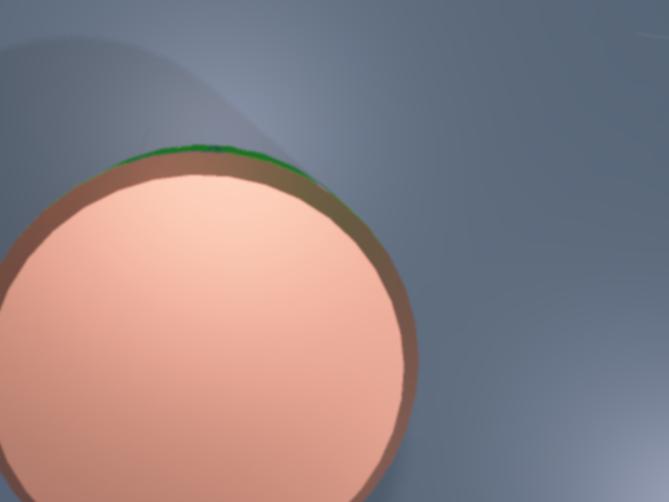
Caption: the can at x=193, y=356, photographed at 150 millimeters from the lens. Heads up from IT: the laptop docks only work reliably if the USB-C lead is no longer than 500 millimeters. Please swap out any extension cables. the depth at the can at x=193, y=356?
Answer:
150 millimeters
